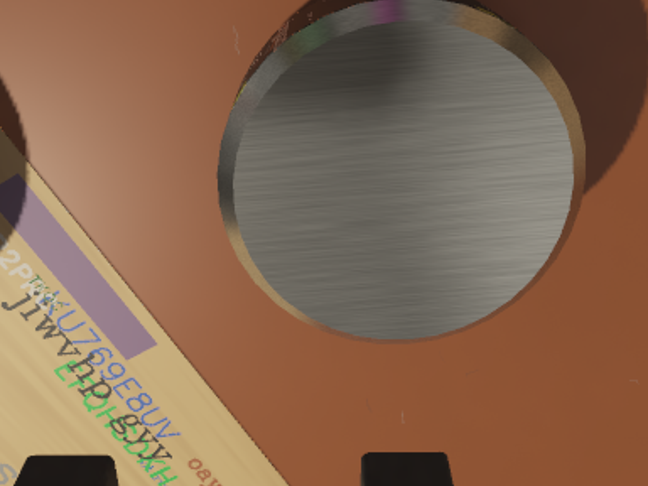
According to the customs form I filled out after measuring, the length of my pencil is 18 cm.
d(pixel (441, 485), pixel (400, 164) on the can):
9 cm.
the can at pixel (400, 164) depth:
17 cm.
